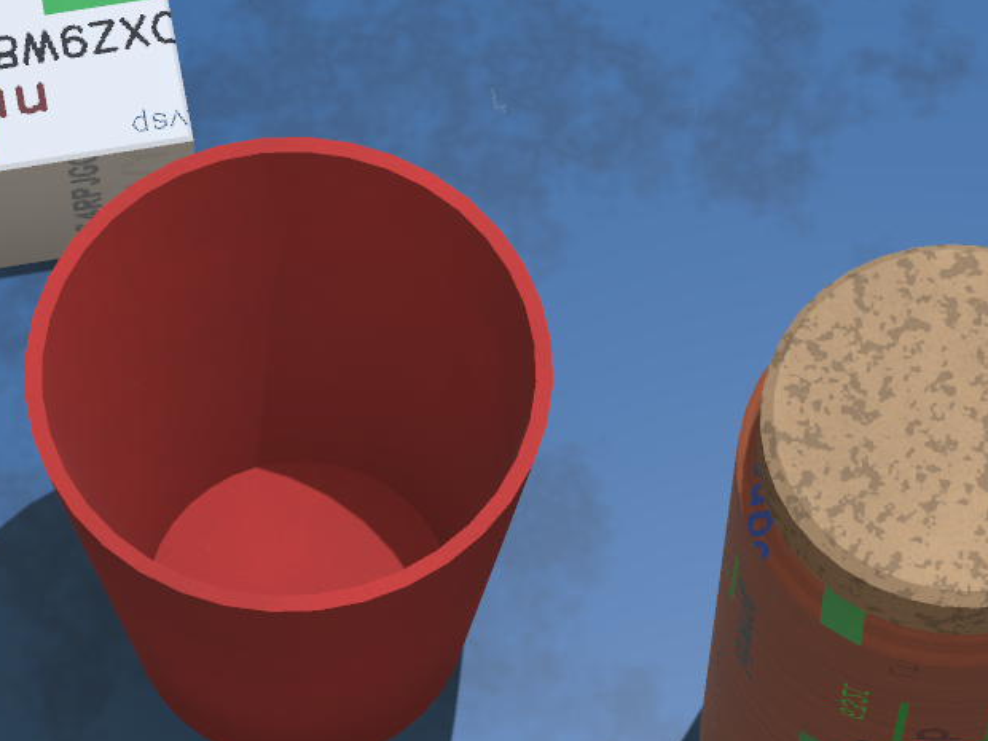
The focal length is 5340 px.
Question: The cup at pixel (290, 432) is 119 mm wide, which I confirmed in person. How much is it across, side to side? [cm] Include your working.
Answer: Real size ≈ 11.9 cm (as stated)
There's nothing to calculate: the width is 11.9 cm.
